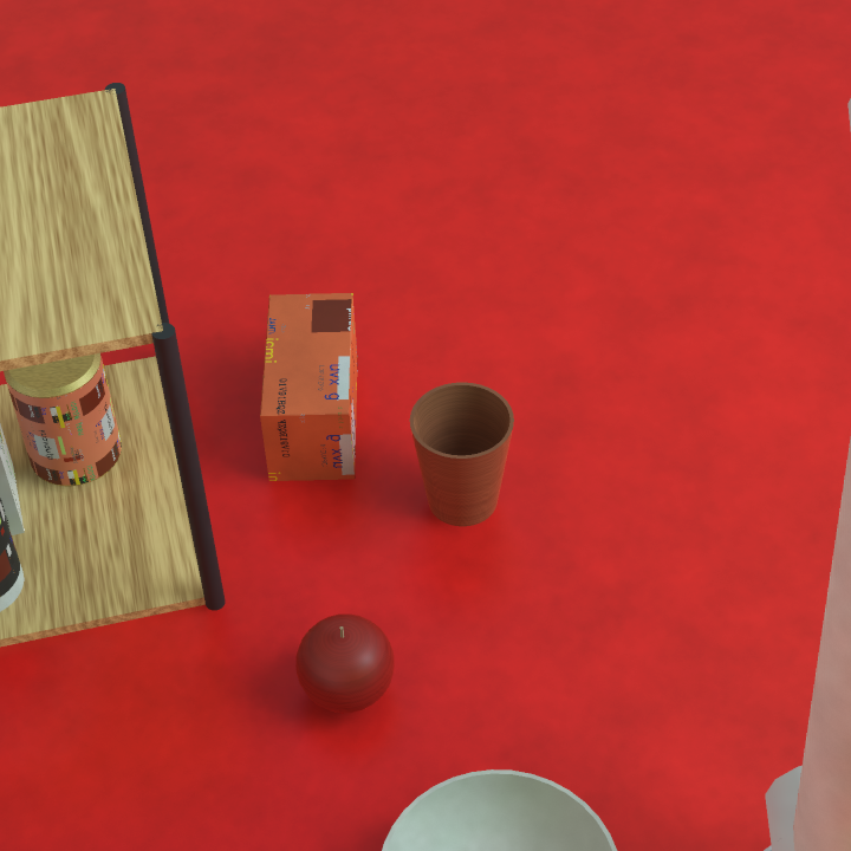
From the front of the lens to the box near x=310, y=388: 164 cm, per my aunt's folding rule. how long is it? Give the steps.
Depth = 164.0 cm (your figure)
Endpoints: (306, 478), (311, 294)
Size in pixels = √((311 - 306)² + (478 - 294)²) = 184 px
Focal length ≈ 1690 px
Physical size = depth × size in pixels / focal length = 164.0 × 184 / 1690 = 17.9 cm
